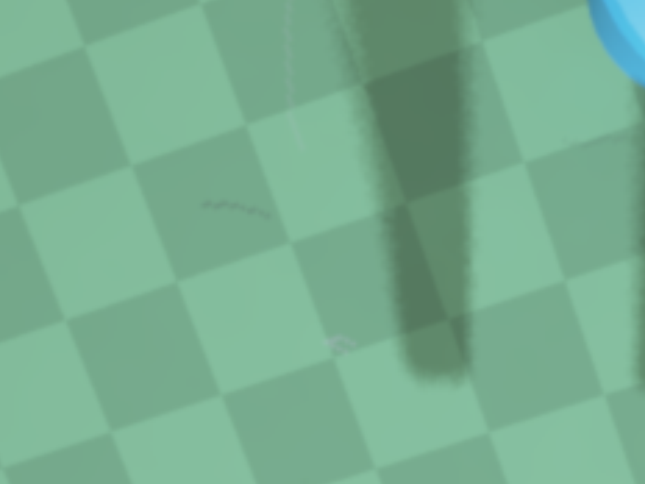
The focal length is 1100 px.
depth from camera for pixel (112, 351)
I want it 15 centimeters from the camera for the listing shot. 15.5 centimeters
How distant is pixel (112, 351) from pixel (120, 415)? 0.9 centimeters
